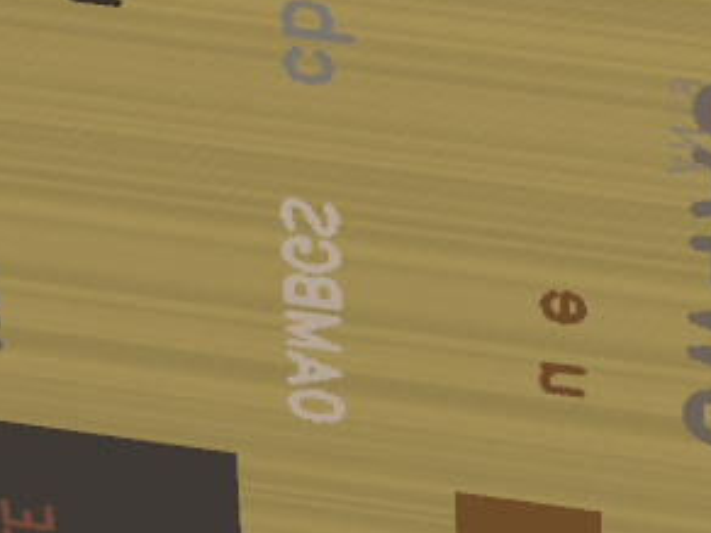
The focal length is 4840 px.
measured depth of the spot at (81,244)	58 cm
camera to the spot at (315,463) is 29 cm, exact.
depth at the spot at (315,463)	29 cm
